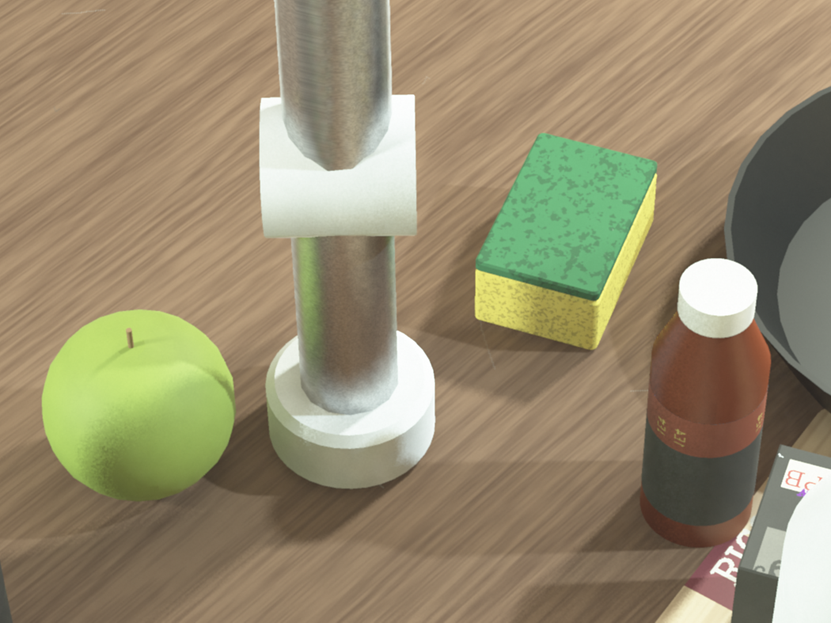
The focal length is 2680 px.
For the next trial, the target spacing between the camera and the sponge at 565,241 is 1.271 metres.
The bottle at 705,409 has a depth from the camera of 1.062 metres.
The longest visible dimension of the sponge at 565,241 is 0.096 metres.
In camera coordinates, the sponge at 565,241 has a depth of 1.195 metres.
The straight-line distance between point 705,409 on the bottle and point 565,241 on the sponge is 0.158 metres.
